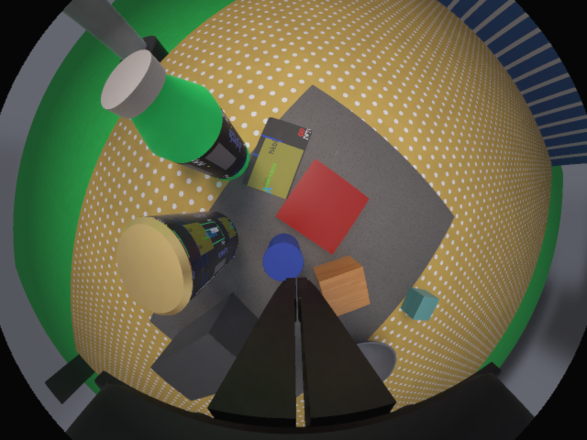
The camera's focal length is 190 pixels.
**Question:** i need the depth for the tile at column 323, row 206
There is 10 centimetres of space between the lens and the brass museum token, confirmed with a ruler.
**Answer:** about 20.8 centimetres

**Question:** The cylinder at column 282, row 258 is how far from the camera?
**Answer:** about 16.1 centimetres

